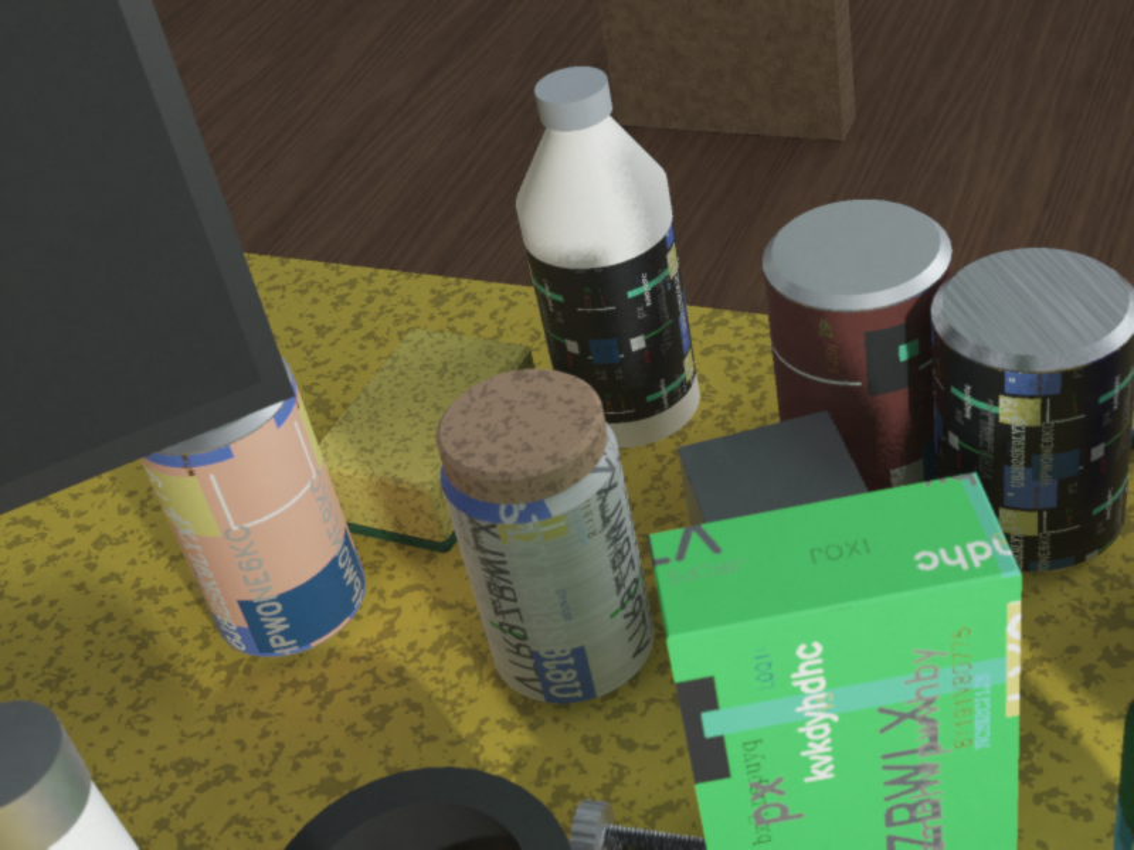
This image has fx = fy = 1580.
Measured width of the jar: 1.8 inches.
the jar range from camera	15.9 inches
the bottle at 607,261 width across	1.8 inches
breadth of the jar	1.8 inches
